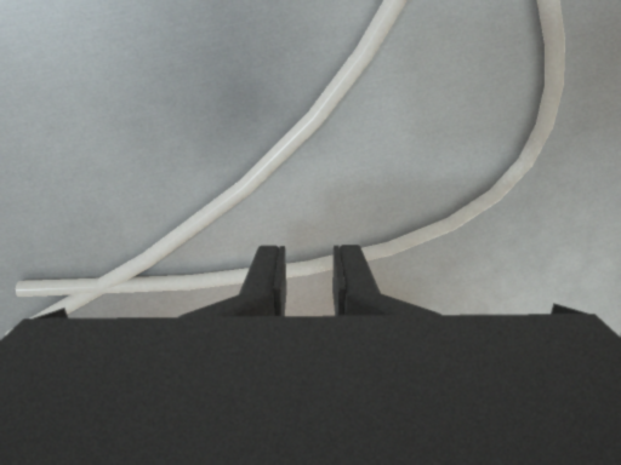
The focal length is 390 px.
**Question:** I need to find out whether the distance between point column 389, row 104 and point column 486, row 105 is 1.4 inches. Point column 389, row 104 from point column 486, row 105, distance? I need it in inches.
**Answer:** 1.6 inches

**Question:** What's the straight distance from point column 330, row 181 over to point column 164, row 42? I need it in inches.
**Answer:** 3 inches

